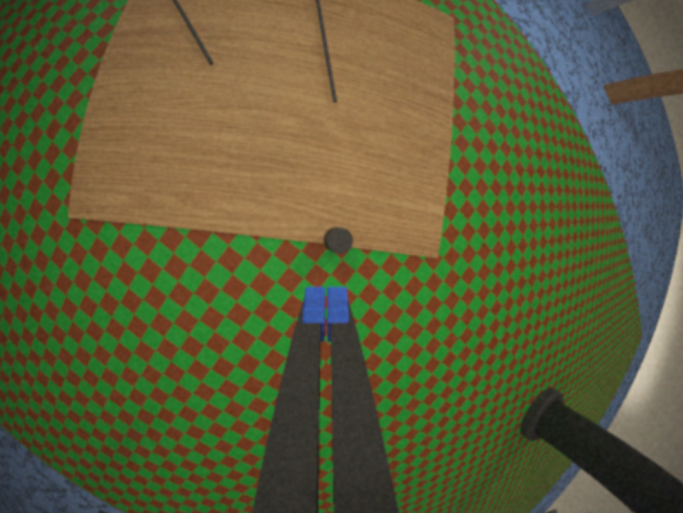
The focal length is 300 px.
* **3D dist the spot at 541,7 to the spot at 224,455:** 238.9 centimetres
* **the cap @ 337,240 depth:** 21.7 centimetres
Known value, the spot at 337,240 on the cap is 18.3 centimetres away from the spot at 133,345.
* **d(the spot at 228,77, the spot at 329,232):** 14.3 centimetres
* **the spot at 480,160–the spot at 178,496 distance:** 46.5 centimetres
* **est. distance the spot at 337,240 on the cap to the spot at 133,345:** 18.3 centimetres
